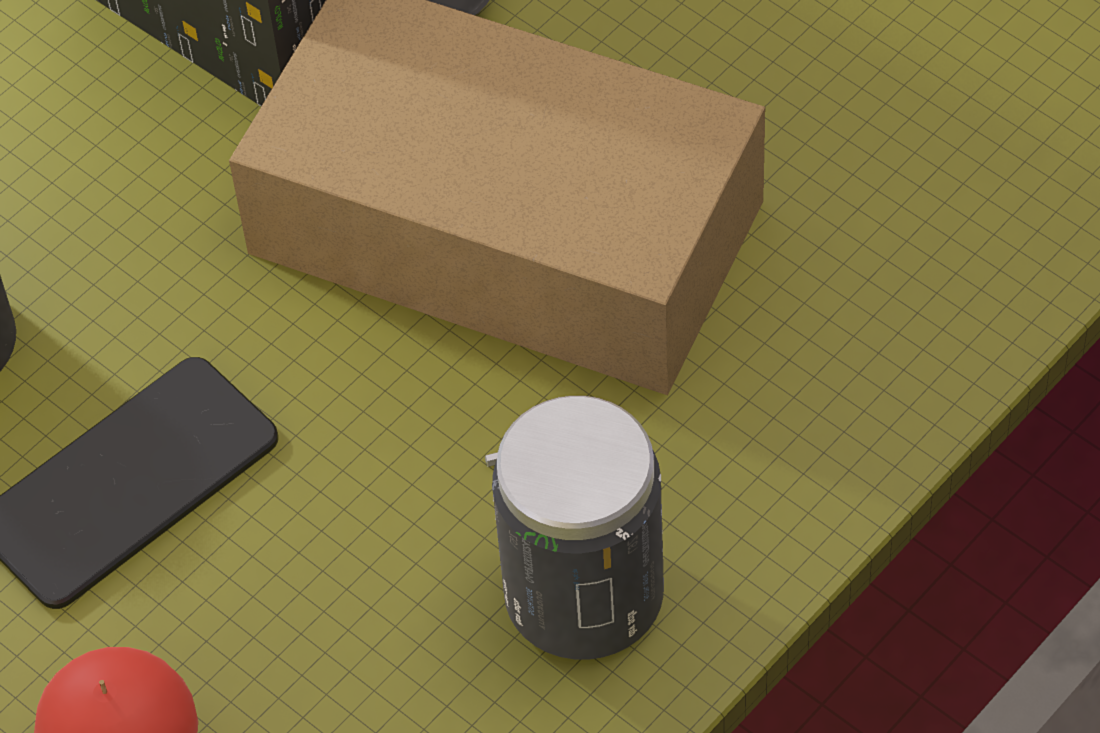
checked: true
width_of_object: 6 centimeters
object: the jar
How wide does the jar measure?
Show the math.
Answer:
True size = 6.0 cm (given)
Answer: 6.0 cm
